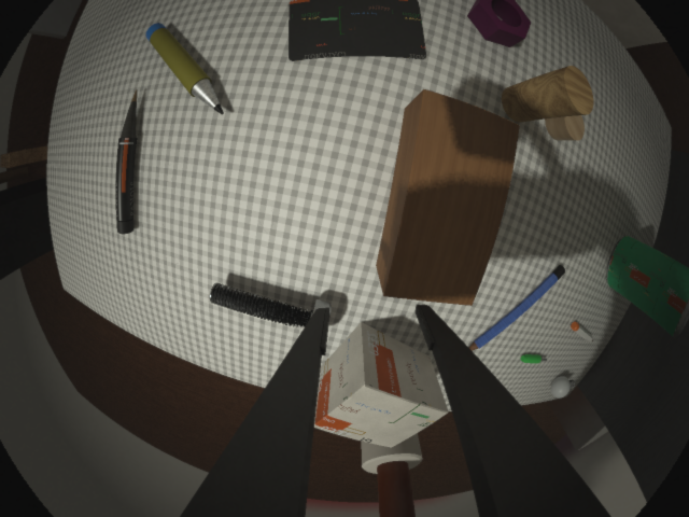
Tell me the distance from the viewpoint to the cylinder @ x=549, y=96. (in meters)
About 0.073 m

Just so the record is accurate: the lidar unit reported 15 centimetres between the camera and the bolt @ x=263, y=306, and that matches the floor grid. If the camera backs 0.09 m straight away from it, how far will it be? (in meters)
0.24 m

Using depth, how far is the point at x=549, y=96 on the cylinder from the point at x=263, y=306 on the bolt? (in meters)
About 0.211 m

